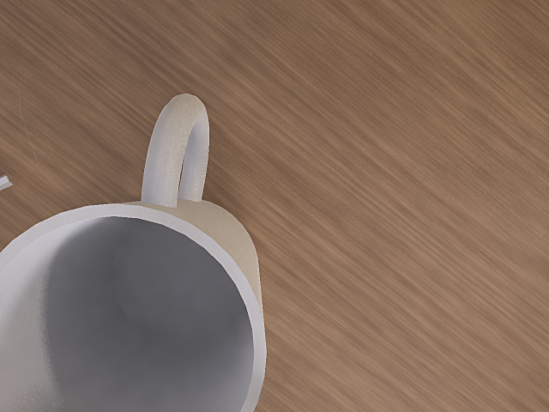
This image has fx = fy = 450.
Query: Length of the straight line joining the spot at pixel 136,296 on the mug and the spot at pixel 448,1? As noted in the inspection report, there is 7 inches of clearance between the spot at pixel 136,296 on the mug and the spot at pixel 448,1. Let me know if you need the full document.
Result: The direct distance between the spot at pixel 136,296 on the mug and the spot at pixel 448,1 works out to 7 inches.
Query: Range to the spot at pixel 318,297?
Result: The depth at the spot at pixel 318,297 is 7.4 inches.
